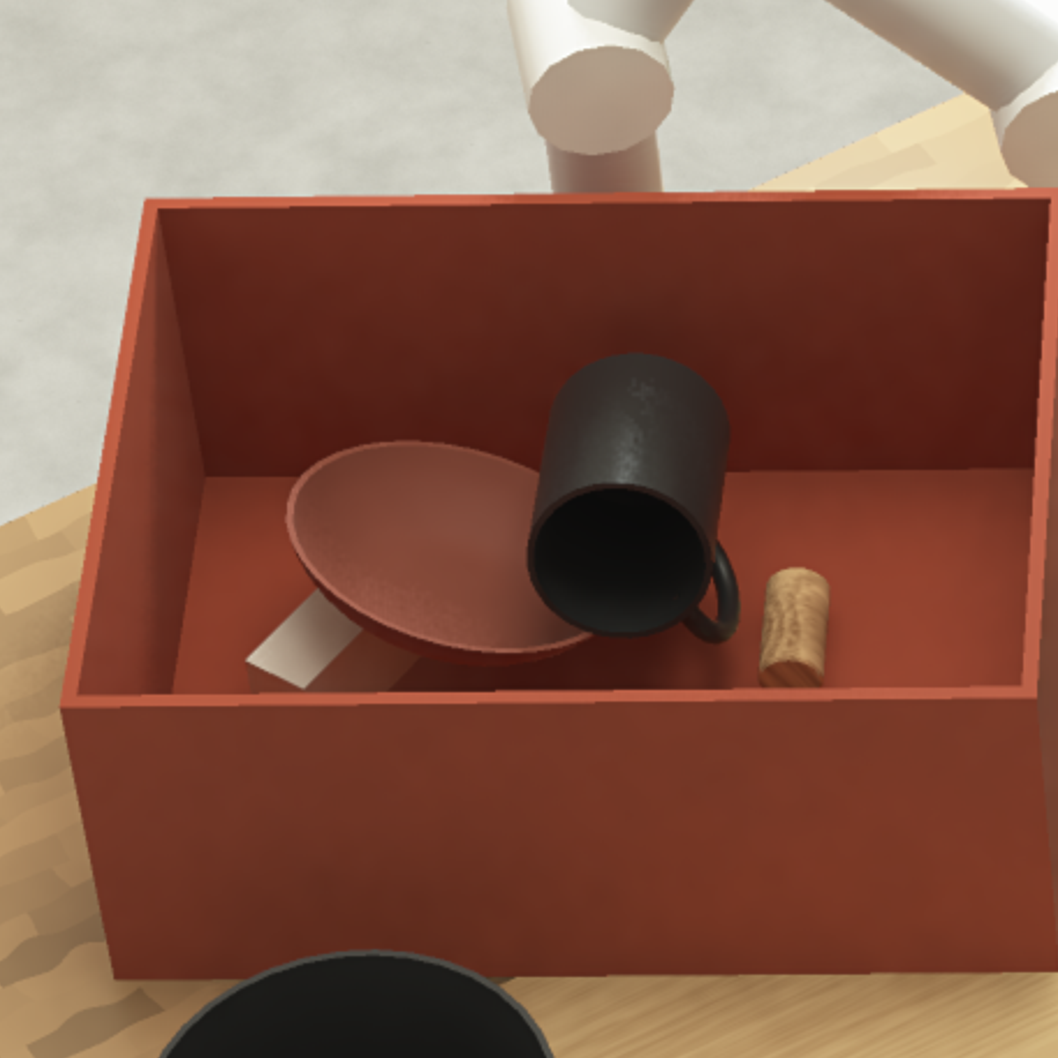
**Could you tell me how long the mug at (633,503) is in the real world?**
Somewhere around 12 centimetres.

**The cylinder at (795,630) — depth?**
Estimated at 373 centimetres.

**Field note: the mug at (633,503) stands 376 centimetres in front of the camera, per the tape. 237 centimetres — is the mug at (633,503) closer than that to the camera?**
no

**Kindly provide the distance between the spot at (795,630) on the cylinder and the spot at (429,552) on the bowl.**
16 centimetres

